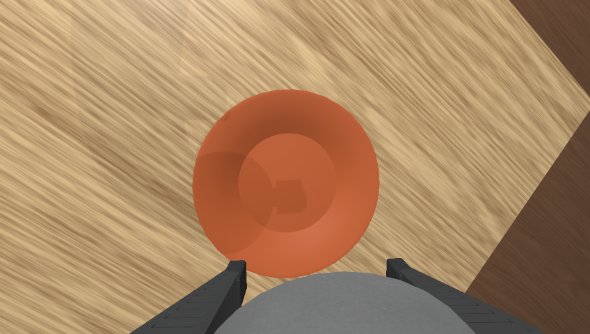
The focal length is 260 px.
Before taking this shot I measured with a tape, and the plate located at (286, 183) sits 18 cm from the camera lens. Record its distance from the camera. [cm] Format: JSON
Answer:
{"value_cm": 18}
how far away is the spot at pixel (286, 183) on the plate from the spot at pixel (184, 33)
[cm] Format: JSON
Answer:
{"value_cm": 11.5}
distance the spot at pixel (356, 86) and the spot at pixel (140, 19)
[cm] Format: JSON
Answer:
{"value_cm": 14.5}
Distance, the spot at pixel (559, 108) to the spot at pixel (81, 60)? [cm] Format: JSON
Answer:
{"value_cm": 36.1}
